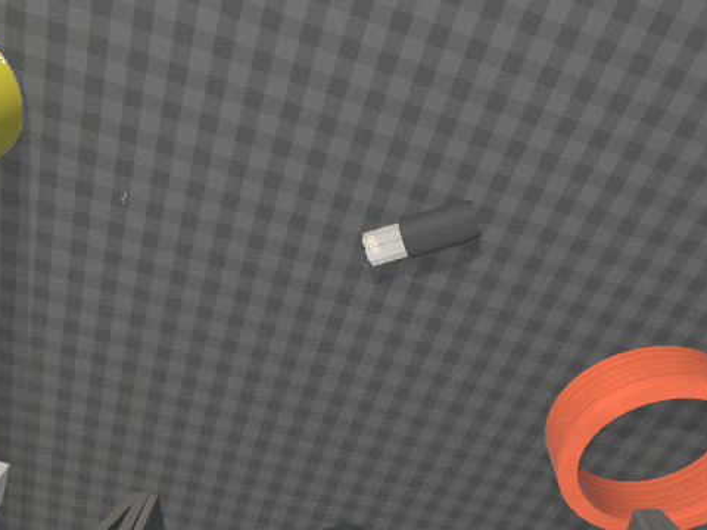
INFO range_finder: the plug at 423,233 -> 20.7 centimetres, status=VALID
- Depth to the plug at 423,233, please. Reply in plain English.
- In camera coordinates, the plug at 423,233 has a depth of 20.7 centimetres.
